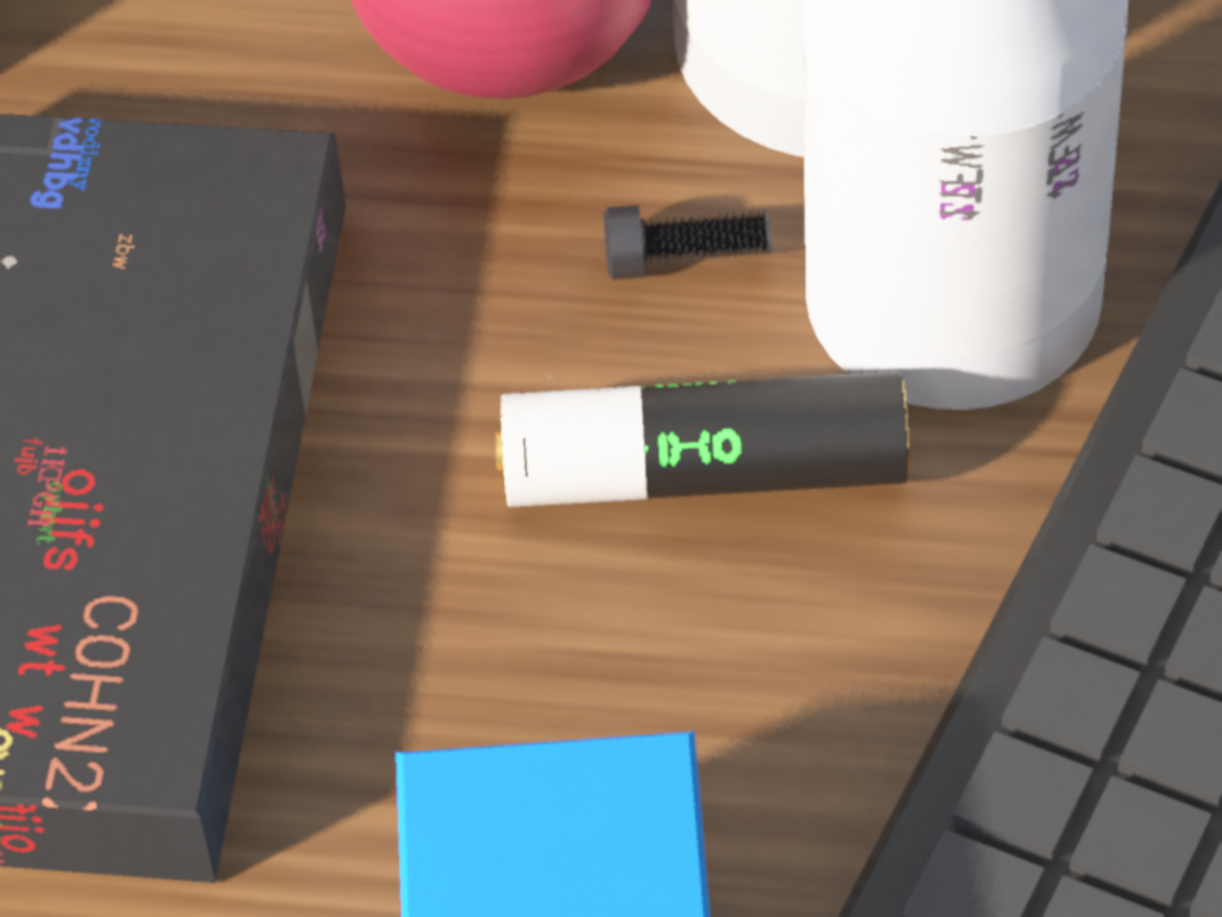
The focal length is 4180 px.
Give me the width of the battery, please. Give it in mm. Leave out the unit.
18

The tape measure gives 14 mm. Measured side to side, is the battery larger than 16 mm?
no

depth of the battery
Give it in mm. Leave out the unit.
528

